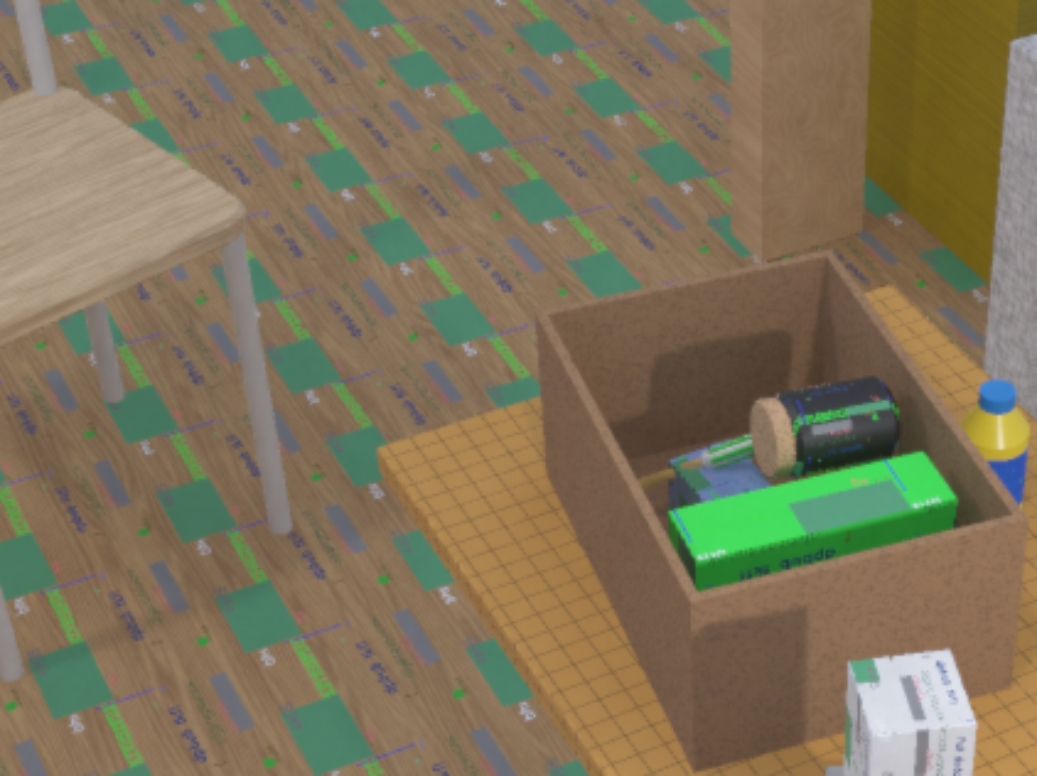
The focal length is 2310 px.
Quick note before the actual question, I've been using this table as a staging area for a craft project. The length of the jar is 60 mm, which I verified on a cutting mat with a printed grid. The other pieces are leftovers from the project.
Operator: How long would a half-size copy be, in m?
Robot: 0.03 metres
